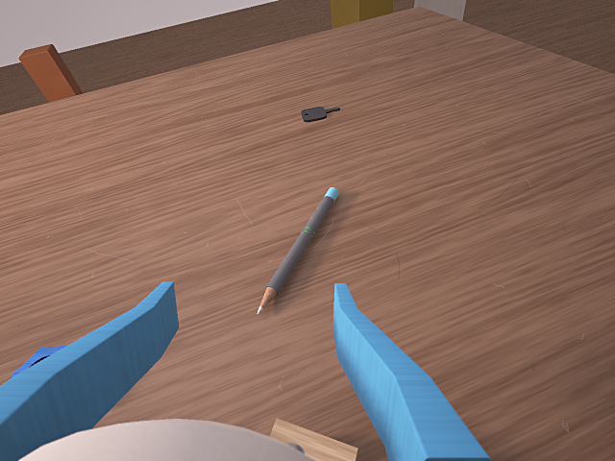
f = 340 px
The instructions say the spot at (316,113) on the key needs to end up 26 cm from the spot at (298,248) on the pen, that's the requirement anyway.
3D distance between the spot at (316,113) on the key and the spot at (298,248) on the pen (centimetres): 21.3
